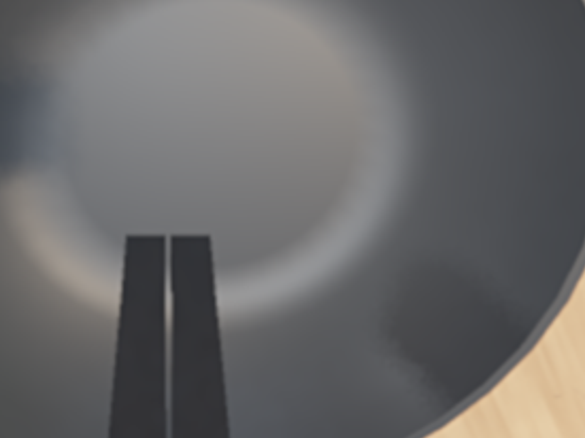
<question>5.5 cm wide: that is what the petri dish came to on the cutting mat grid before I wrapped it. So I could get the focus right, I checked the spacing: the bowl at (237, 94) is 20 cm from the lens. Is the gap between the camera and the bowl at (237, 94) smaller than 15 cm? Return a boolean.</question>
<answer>False</answer>
